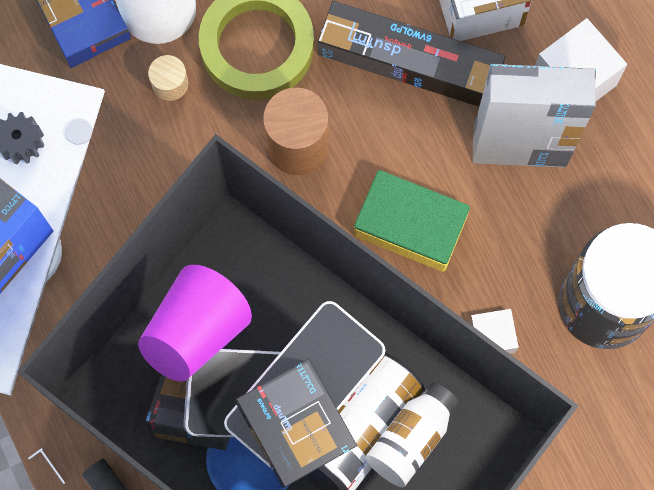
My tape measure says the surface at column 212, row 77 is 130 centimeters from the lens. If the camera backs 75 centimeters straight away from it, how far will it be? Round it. 205 centimeters
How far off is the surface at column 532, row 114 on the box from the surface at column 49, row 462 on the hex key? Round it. 46 centimeters
